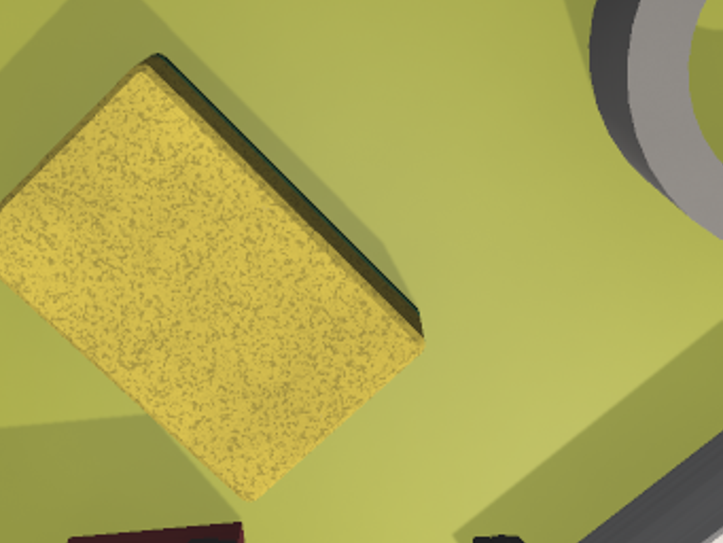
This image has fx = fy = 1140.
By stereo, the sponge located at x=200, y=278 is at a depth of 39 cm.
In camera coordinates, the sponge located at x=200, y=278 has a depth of 39 cm.
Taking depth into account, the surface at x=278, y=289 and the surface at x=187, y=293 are 3 cm apart.
